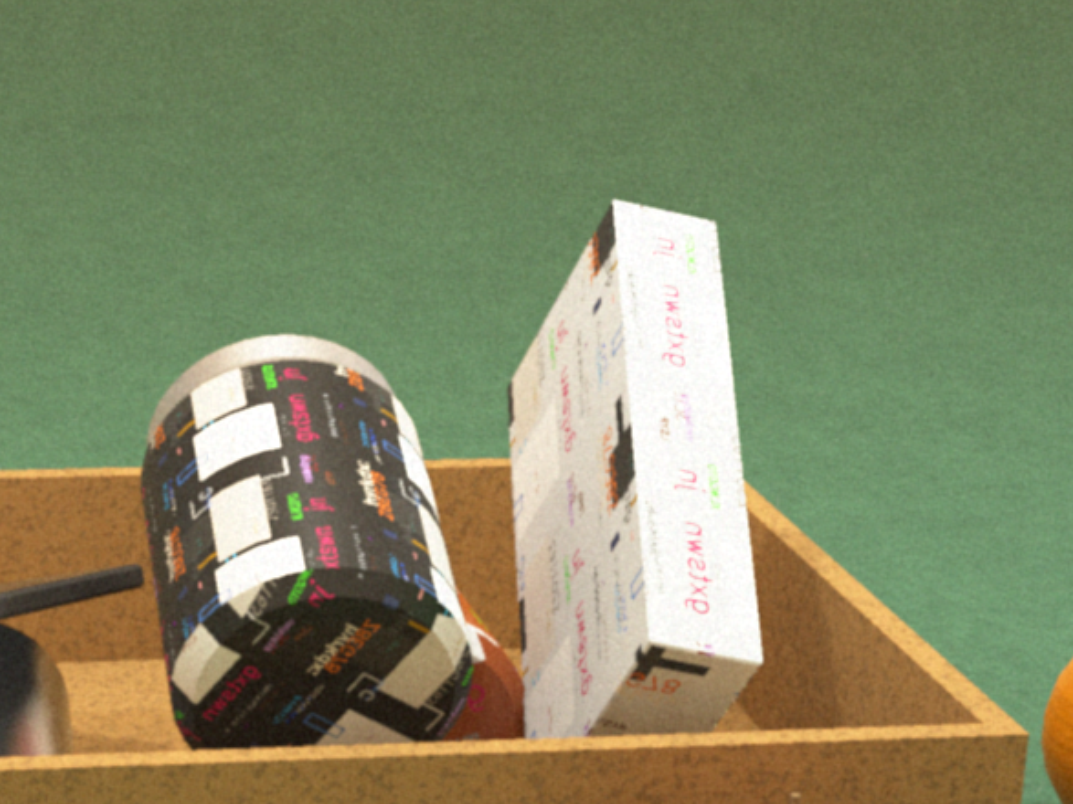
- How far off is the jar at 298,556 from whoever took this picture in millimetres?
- 948 millimetres
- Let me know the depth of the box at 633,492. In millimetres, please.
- 995 millimetres
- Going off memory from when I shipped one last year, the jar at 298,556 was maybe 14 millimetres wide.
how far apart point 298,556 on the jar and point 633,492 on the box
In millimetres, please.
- 116 millimetres
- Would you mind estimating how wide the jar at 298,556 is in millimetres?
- 86 millimetres
